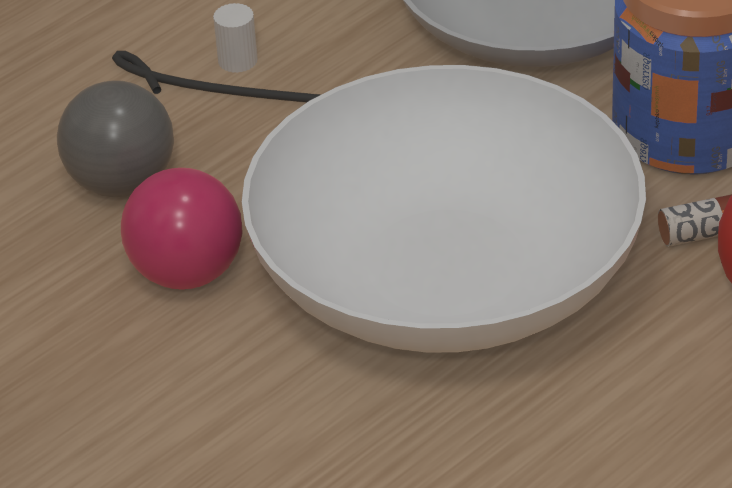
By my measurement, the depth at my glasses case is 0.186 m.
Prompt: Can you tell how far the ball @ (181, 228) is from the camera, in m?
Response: 1.199 m

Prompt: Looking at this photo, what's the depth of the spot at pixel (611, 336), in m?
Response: 1.202 m

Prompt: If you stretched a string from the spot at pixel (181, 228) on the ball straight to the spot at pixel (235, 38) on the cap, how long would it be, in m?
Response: 0.177 m

